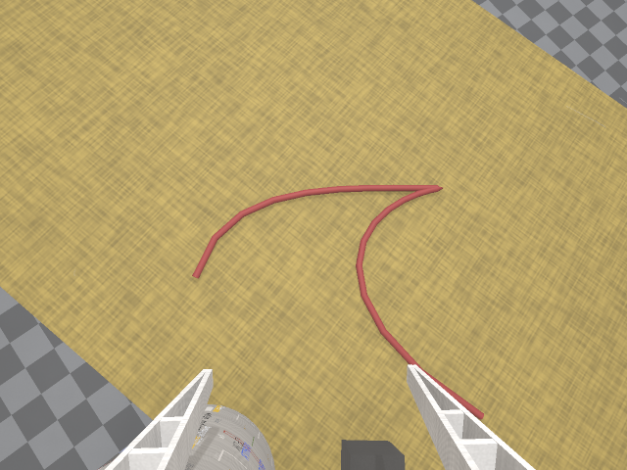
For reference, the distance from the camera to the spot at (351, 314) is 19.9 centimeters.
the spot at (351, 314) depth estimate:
19.9 centimeters
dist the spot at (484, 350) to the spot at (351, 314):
7.2 centimeters
